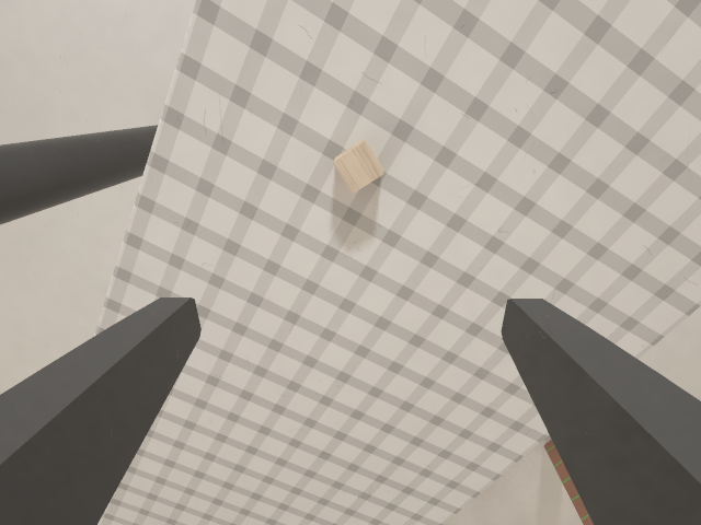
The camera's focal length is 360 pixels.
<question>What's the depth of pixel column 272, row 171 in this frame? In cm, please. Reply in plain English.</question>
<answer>31.1 cm from the camera.</answer>
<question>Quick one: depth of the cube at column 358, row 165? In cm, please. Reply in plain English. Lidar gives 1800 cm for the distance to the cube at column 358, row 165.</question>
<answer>1800 cm can't be right. It looks like about 27.7 cm.</answer>
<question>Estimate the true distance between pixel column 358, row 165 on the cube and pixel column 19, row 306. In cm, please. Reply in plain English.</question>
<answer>Roughly 146.4 cm in a straight line.</answer>
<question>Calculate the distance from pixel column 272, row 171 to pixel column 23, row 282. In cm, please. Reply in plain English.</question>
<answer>About 131.1 cm.</answer>
